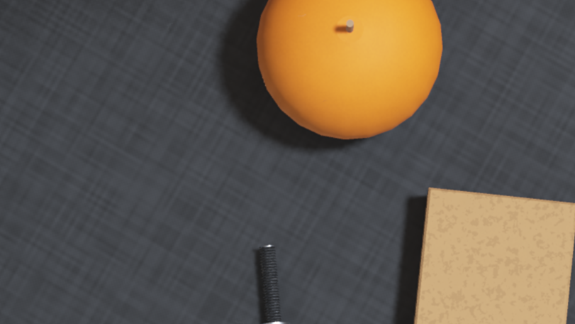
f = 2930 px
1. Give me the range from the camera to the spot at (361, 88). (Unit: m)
0.984 m
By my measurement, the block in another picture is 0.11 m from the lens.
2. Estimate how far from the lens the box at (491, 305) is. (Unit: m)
1.006 m
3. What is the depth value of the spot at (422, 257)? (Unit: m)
1.009 m
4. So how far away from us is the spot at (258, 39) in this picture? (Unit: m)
1.005 m
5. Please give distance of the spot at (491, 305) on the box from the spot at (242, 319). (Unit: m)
0.089 m
